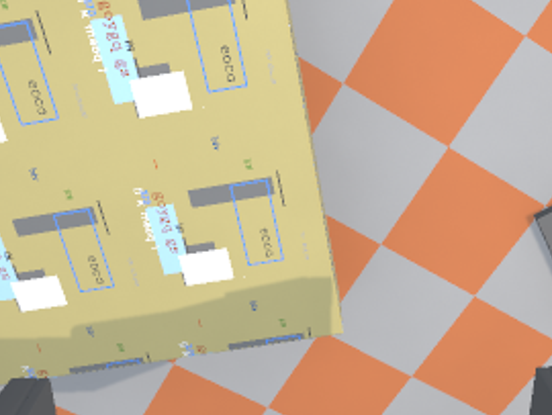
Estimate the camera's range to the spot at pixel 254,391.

About 24.2 cm

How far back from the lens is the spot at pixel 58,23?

About 17.4 cm

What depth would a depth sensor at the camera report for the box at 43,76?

About 17.9 cm

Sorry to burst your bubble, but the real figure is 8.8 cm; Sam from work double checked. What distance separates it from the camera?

8.8 cm

